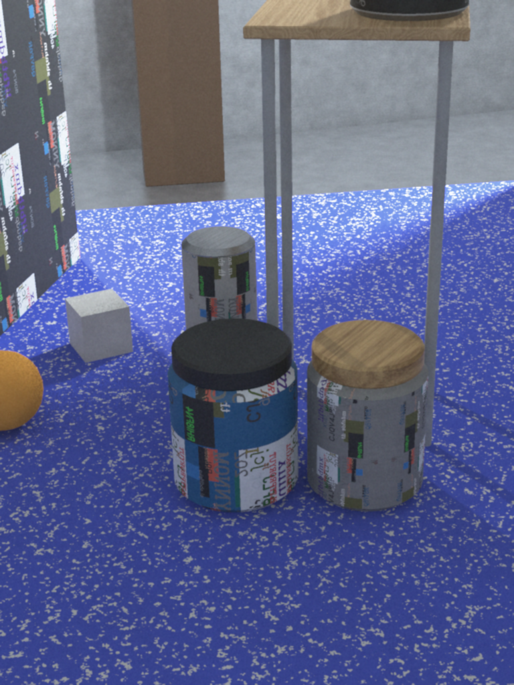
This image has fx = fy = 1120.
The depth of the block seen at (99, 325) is 91 centimetres.
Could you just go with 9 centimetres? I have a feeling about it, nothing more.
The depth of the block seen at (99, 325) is 91 centimetres.
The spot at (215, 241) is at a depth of 79 centimetres.
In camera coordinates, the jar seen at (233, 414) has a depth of 68 centimetres.
